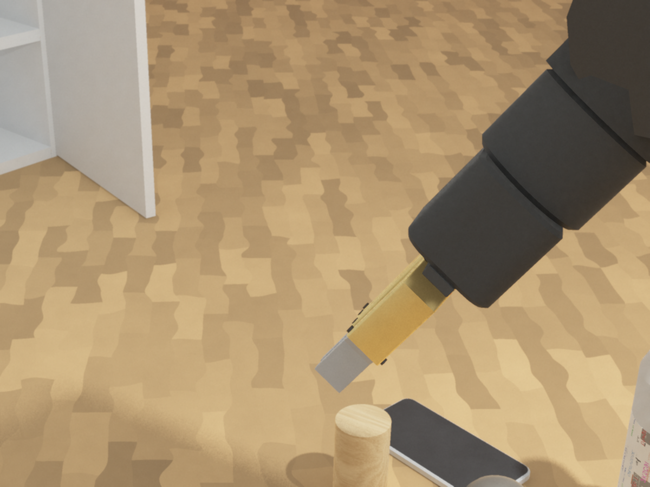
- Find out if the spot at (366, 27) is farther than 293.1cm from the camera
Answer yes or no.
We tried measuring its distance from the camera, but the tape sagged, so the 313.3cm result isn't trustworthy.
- No.
